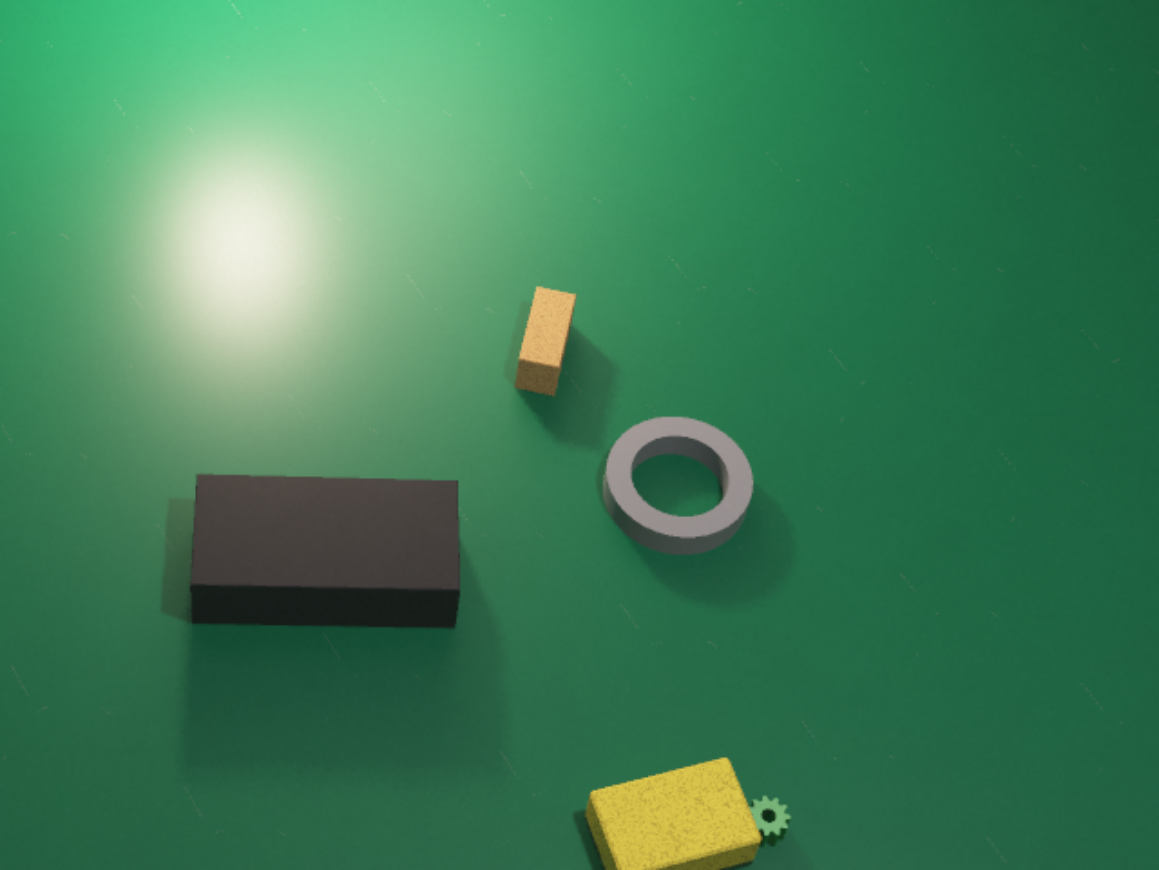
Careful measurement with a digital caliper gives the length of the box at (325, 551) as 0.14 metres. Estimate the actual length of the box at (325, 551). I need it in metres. 0.14 m
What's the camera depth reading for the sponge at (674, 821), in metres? approx. 1.18 m
